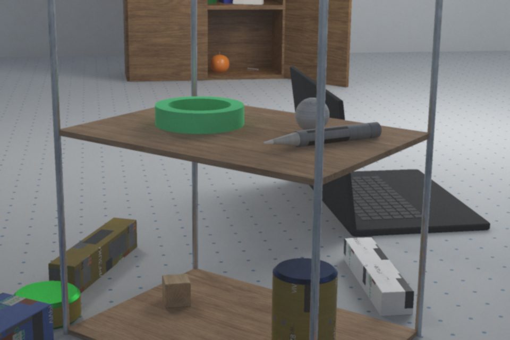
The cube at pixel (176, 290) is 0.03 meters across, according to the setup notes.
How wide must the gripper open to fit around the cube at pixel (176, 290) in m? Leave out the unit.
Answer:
0.03
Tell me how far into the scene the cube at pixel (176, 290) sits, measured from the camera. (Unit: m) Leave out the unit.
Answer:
0.961
